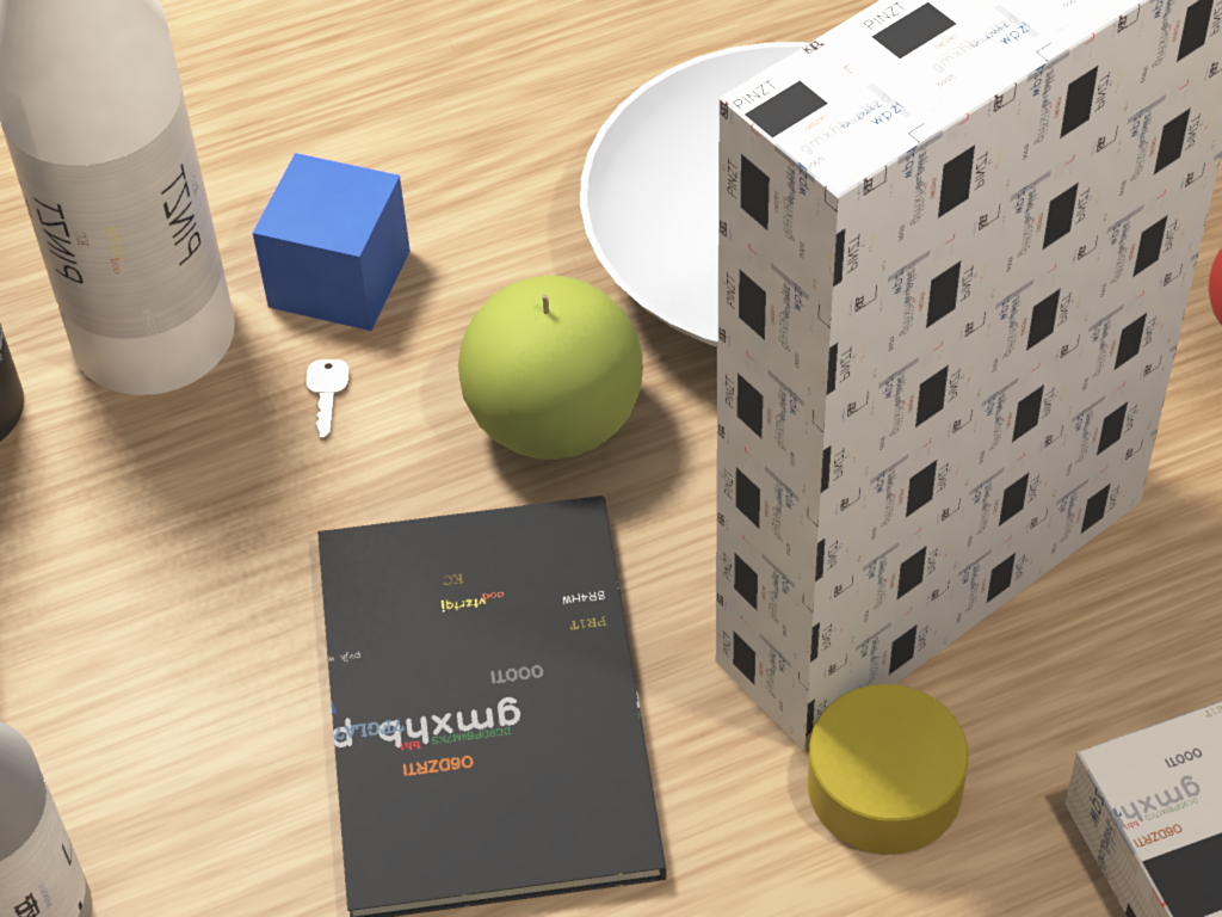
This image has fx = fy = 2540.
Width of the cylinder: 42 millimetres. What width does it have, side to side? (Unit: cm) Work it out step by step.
Physical size = 4.2 cm (your figure)
No estimate is needed, so the answer is 4.2 cm.
